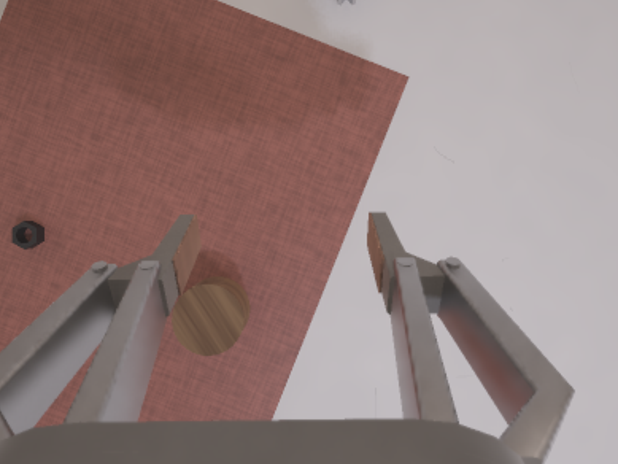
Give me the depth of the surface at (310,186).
27.8 cm
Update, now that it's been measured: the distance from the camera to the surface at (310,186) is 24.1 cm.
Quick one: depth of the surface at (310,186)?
24.1 cm
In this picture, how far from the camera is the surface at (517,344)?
9.1 cm
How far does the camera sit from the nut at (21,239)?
24 cm
